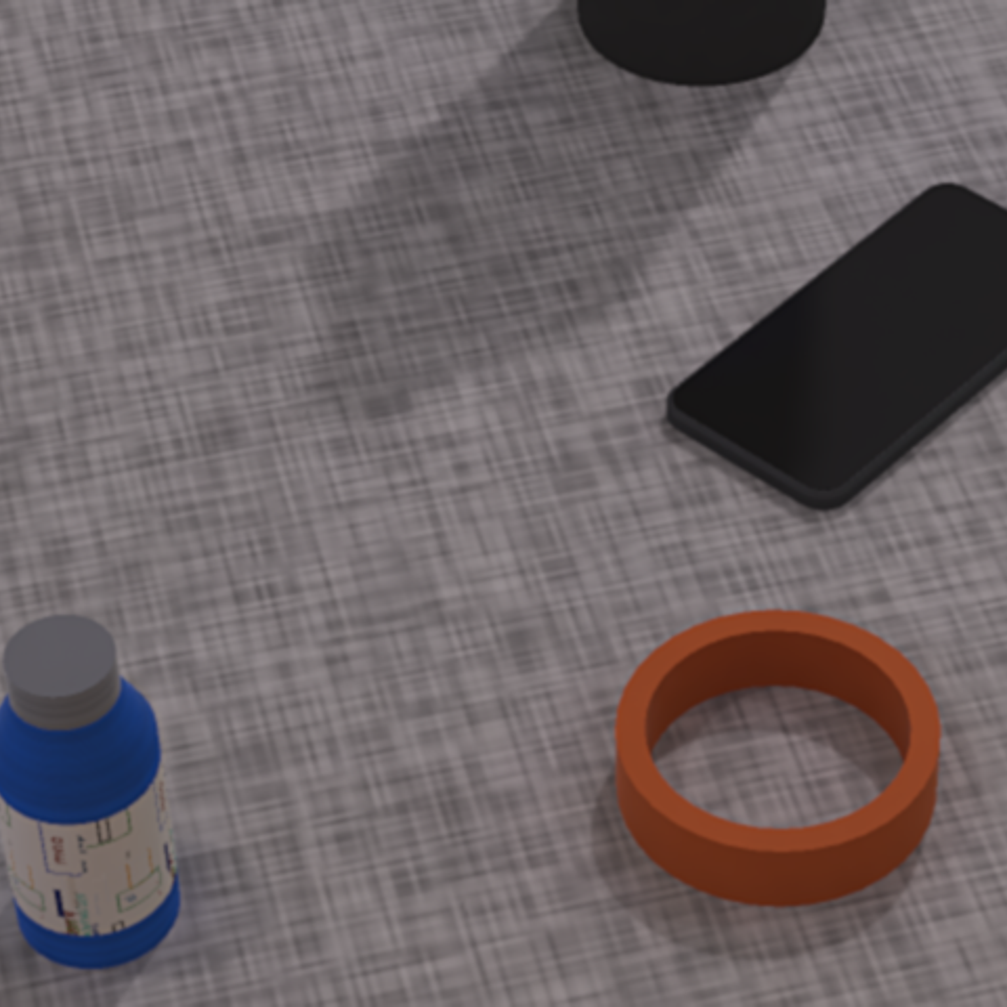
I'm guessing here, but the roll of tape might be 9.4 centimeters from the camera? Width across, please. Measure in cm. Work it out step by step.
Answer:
Distance ≈ 113.7 cm
Opposite edges: (615, 758), (938, 758)
Size in the image = 938 - 615 = 323 px
Focal length ≈ 4020 px
Real size = distance · size in the image / focal length = 113.7 · 323 / 4020 = 9.1 cm
